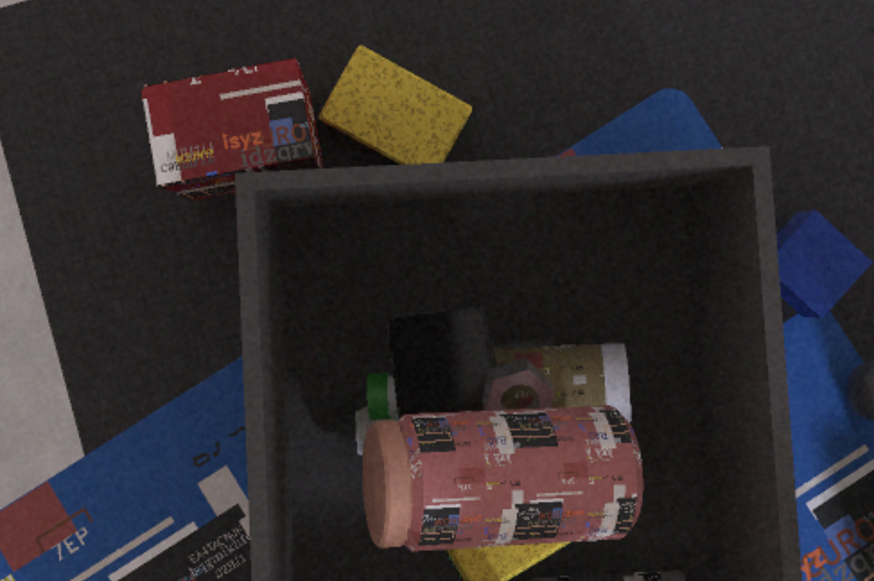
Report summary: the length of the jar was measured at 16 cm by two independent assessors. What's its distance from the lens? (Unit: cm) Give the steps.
Real size = 16.0 cm (your figure)
Edges: (362, 485), (642, 468)
Size in the image = sqrt((642 - 362)^2 + (485 - 468)^2) = 281 px
Focal length: about 1640 px
Depth = focal length * real size / size in the image = 1640 * 16.0 / 281 = 93.4 cm
